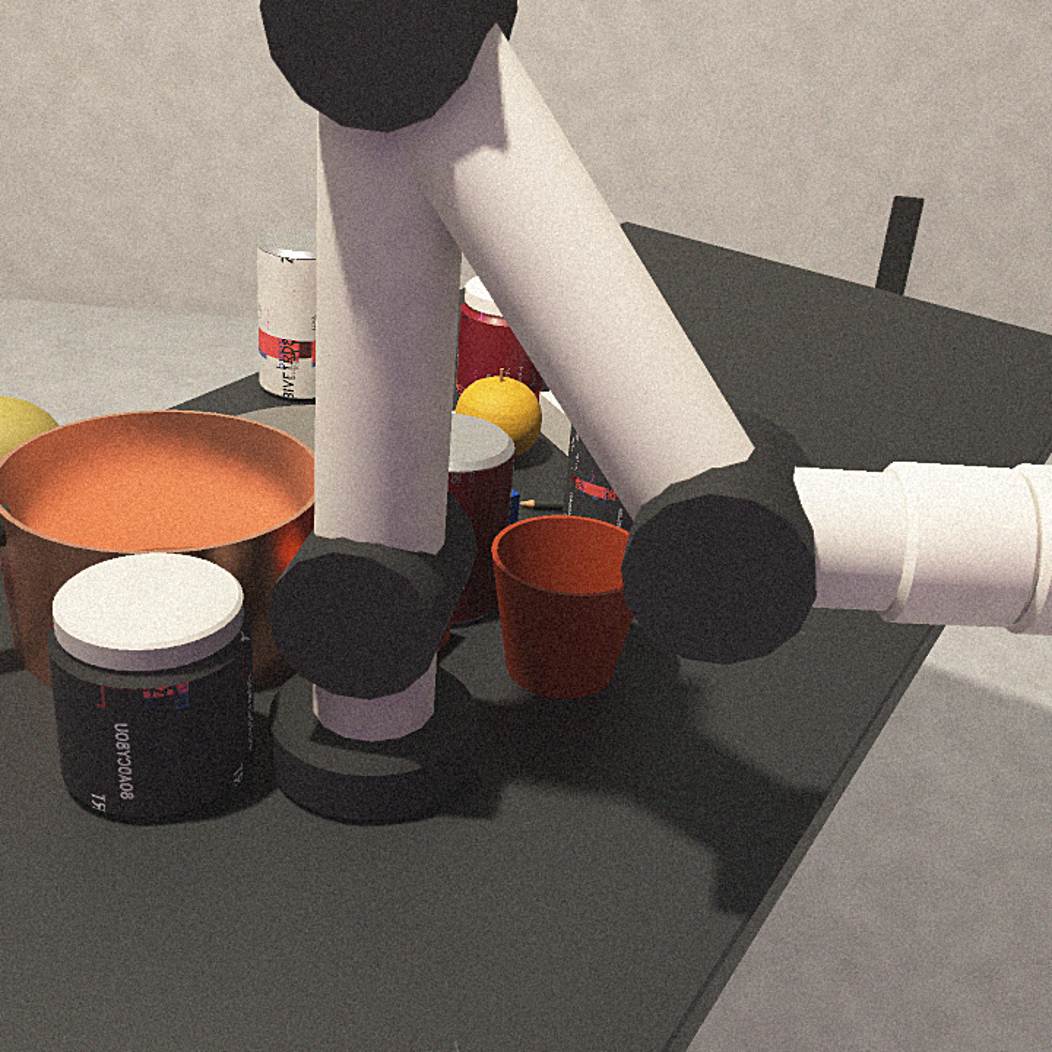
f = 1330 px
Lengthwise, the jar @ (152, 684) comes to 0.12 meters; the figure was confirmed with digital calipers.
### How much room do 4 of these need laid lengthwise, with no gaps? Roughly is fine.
It works out to 0.48 meters.

